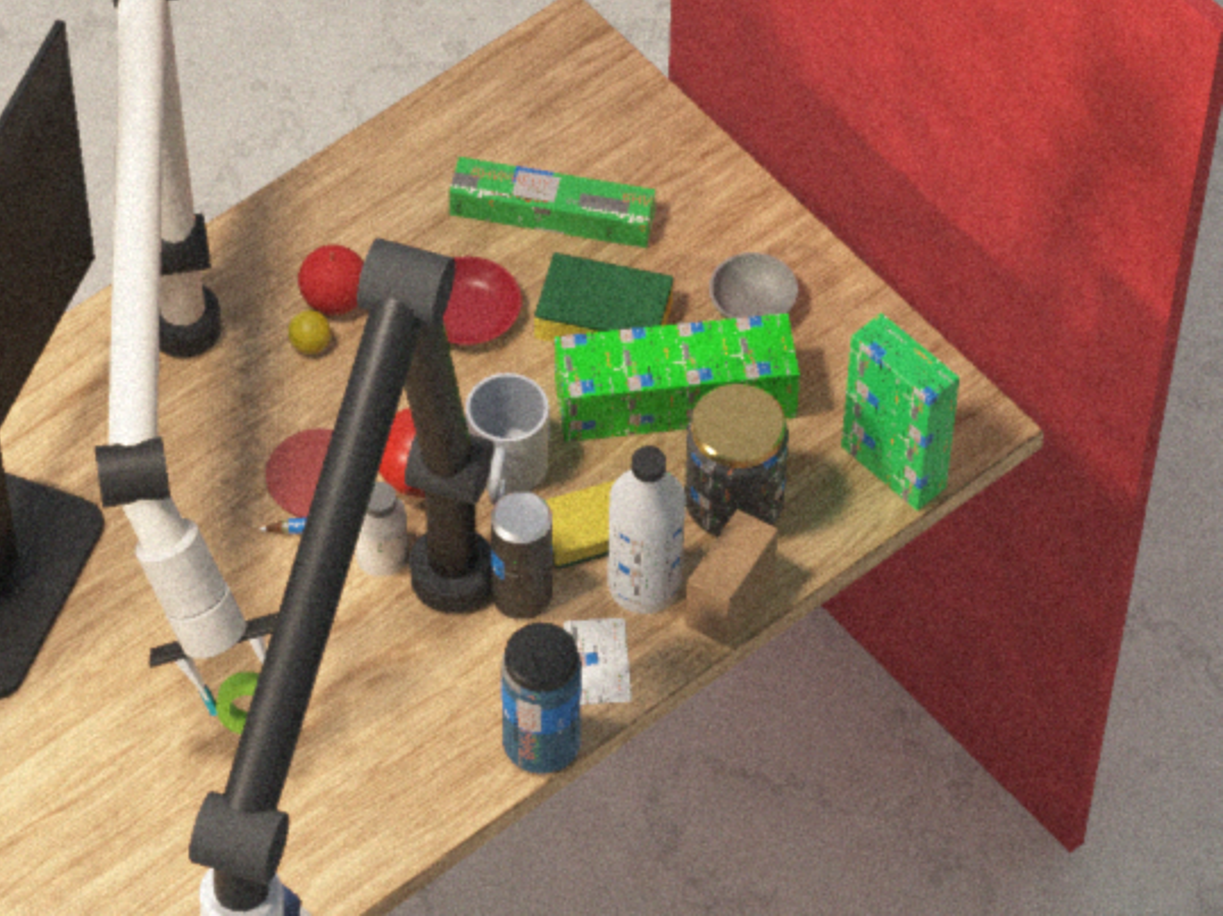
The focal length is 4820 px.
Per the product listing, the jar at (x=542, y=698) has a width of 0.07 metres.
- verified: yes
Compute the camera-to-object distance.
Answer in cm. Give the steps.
Actual span ≈ 7.0 cm (your figure)
Endpoints: (503, 697), (580, 697)
Span in pixels = 580 - 503 = 77 px
Depth = focal length × actual span / span in pixels = 4820 × 7.0 / 77 = 438.2 cm
